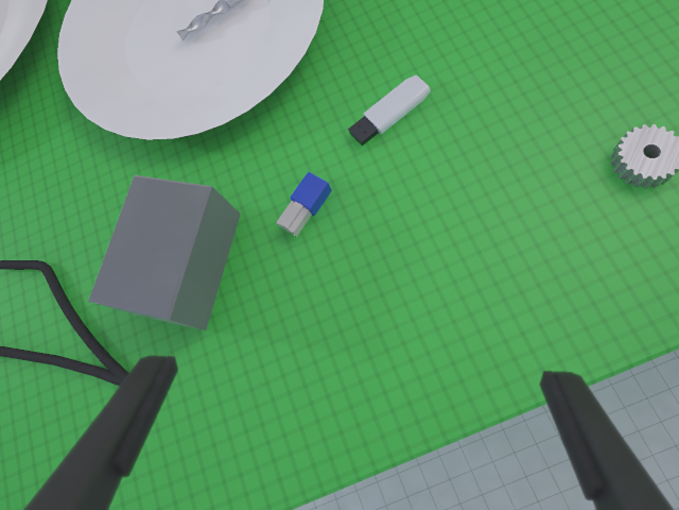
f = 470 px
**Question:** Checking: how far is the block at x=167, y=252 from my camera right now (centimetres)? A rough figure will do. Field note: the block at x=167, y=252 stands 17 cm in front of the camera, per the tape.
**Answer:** 17 cm

